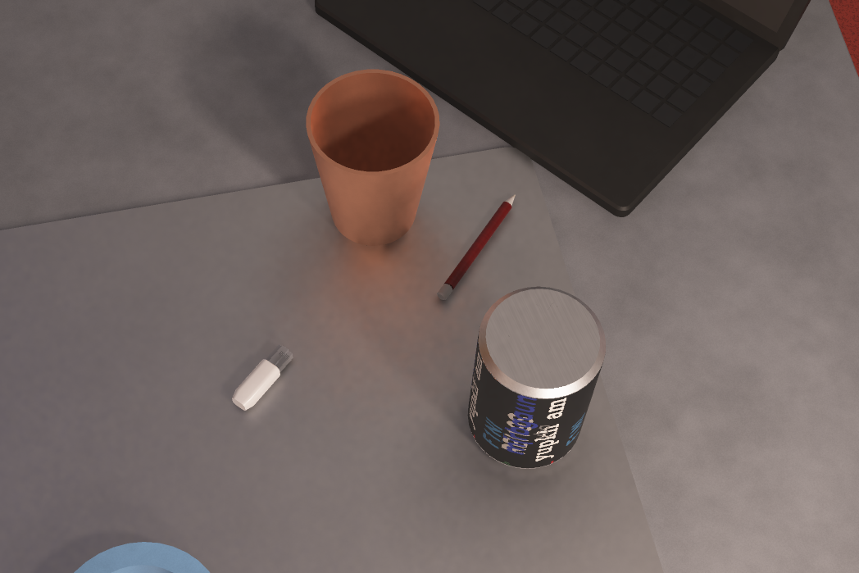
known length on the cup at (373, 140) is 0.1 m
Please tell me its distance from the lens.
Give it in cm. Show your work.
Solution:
True span ≈ 10.0 cm (given)
Edge pixels: (357, 70), (405, 233)
Span in the image = sqrt((405 - 357)^2 + (233 - 70)^2) = 170 px
Focal length ≈ 1260 px
Distance from the camera = focal length * true span / span in the image = 1260 * 10.0 / 170 = 74.1 cm
